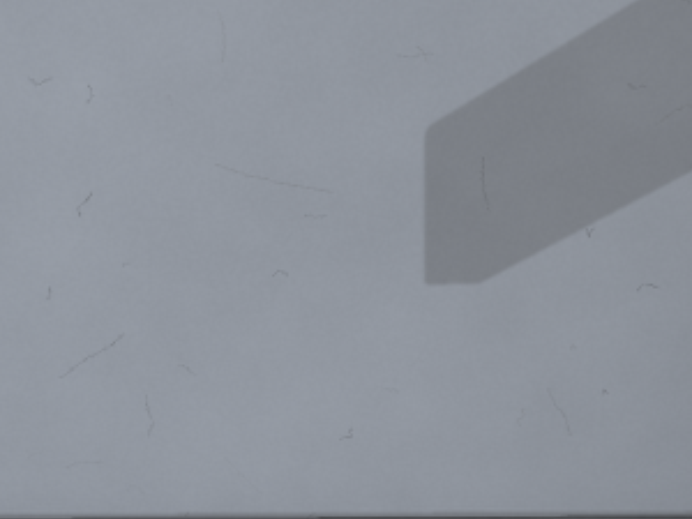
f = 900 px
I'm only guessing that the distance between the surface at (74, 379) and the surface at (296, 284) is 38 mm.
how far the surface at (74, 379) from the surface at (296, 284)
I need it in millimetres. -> They're about 43 mm apart.
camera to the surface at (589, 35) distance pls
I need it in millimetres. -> Looks like 140 mm.
